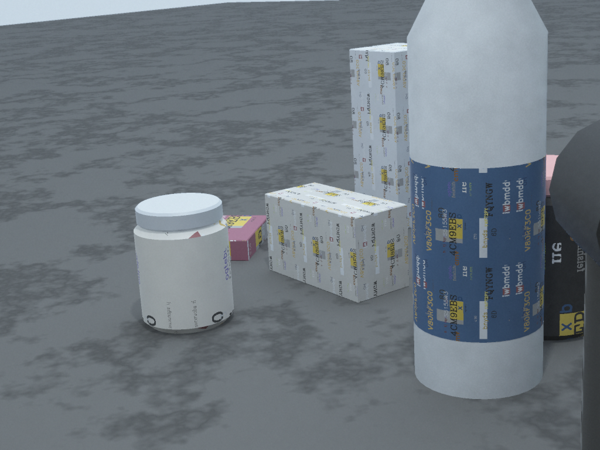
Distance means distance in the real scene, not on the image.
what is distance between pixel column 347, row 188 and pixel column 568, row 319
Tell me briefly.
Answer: About 543 mm, straight-line.
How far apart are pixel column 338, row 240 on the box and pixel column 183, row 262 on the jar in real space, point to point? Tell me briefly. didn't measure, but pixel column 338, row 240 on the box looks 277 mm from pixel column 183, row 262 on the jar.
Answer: Close to 143 mm.
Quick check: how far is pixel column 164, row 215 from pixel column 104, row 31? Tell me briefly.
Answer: Straight line: 3973 mm.
